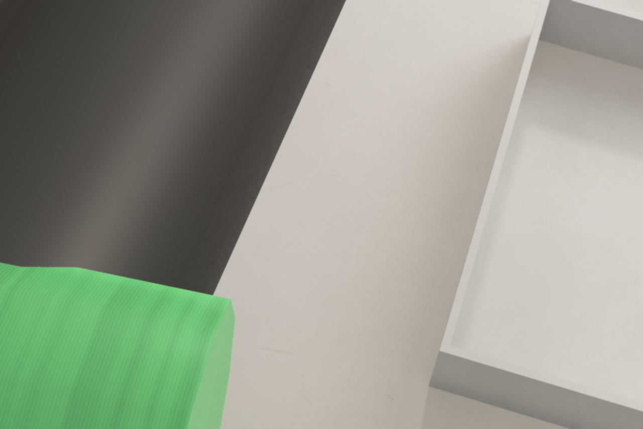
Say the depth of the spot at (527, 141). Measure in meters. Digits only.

0.94

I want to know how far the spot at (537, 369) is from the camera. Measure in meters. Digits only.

0.885

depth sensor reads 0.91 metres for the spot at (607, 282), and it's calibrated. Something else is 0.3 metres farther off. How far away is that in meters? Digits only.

1.21

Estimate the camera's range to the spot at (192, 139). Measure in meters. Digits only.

0.361

